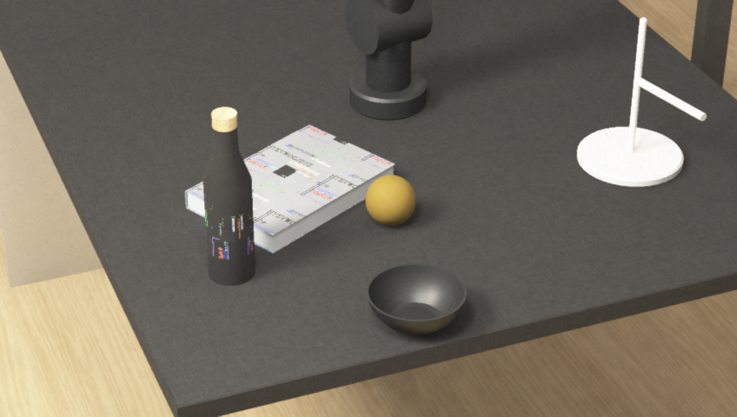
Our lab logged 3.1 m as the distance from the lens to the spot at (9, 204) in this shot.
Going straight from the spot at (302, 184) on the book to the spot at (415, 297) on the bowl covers 0.3 m.
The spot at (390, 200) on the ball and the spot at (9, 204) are 1.1 m apart.
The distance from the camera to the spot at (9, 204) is 3.1 m.
